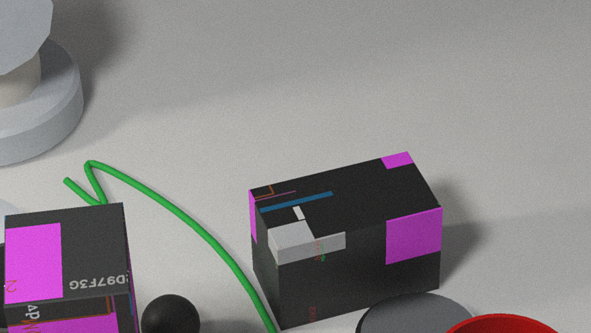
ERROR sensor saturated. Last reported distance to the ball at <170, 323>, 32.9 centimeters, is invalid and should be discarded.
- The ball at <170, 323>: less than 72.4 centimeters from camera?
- No
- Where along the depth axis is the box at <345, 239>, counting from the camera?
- 100.4 centimeters
